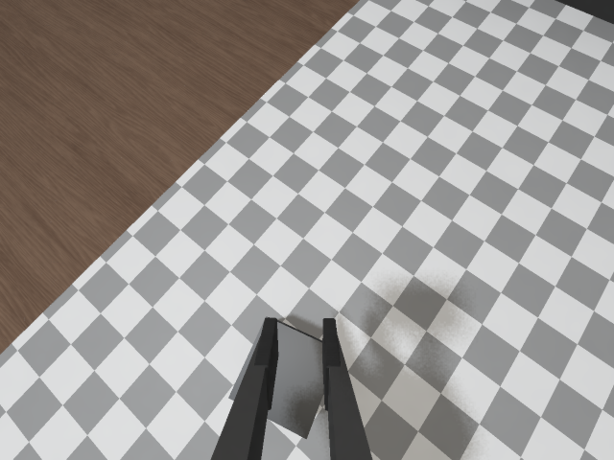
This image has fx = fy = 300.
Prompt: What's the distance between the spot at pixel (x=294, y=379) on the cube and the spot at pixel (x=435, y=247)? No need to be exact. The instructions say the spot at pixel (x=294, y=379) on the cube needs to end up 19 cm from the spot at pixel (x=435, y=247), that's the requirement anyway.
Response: 17 cm.

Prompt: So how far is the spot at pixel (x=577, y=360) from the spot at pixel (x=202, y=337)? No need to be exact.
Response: 31 cm.

